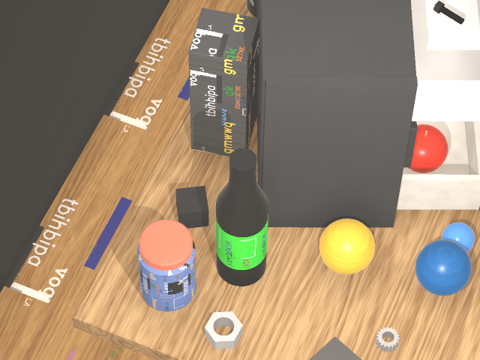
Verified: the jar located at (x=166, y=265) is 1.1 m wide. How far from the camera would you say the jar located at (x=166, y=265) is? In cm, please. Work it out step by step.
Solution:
1.1 m can't be right, so I'll go by the picture.
Real size ≈ 6.5 cm
Edges: (139, 266), (195, 264)
Apparent size = √((195 − 139)² + (266 − 264)²) = 56 px
Focal length ≈ 1640 px
Distance = focal length × real size ÷ apparent size = 1640 × 6.5 ÷ 56 = 190.4 cm
